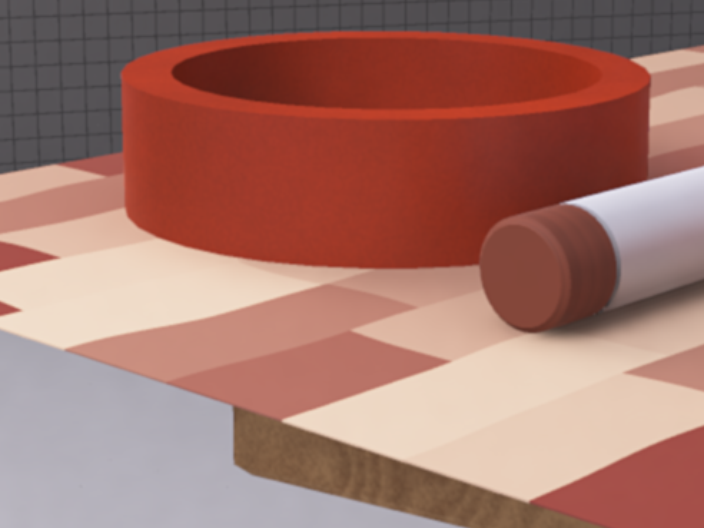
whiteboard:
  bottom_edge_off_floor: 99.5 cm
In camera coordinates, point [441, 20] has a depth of 327.2 cm.
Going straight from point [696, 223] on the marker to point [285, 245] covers 6.6 cm.
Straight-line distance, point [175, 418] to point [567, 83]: 178.4 cm.
